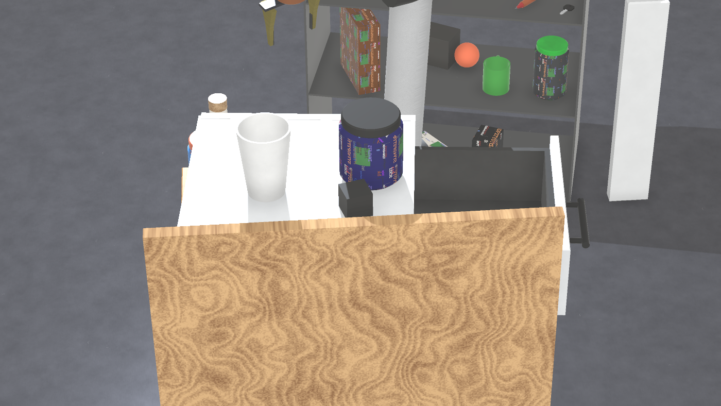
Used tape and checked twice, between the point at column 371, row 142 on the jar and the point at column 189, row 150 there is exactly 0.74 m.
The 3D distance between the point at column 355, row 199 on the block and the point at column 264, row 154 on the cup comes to 0.14 m.
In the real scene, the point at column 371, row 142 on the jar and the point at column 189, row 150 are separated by 0.74 m, point to point.
